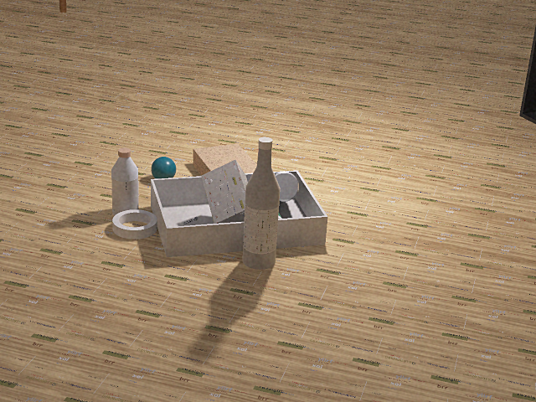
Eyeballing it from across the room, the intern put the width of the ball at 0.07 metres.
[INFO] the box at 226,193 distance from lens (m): 2.25
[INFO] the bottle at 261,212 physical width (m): 0.07
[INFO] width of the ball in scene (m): 0.06
